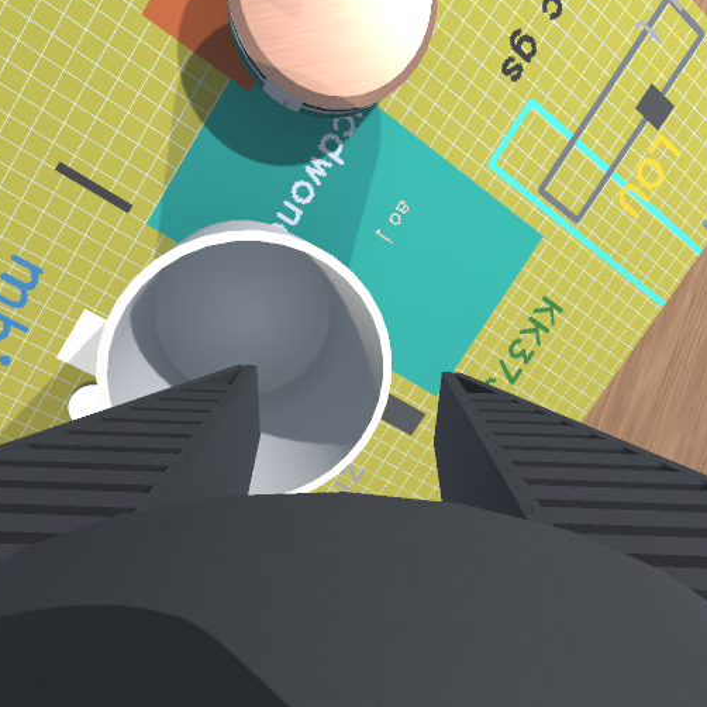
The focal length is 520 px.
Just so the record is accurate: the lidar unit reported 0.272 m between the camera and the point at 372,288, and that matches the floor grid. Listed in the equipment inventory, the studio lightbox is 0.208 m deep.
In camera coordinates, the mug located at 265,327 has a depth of 0.261 m.
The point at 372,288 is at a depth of 0.272 m.
